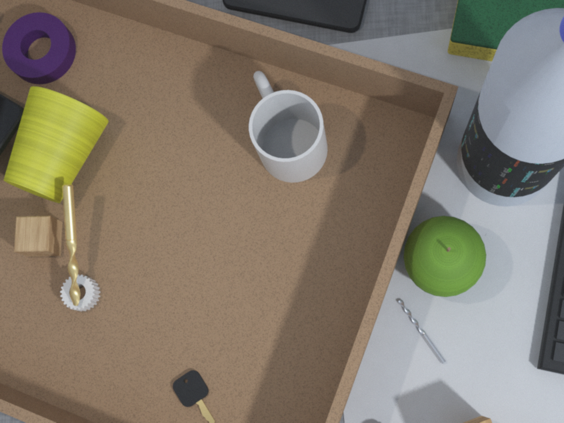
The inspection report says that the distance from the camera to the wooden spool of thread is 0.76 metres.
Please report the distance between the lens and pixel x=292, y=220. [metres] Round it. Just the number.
0.77

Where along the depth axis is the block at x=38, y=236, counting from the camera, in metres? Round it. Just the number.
0.76

